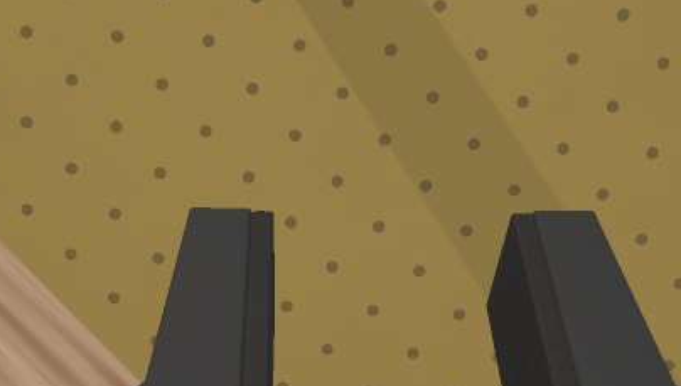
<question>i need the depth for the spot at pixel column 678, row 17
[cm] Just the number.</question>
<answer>25.7</answer>
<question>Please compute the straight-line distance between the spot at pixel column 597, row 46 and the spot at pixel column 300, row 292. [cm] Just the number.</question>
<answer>11.8</answer>
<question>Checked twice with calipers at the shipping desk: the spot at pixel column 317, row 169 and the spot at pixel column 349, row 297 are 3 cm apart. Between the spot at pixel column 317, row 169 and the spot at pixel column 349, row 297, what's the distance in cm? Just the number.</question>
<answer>3</answer>
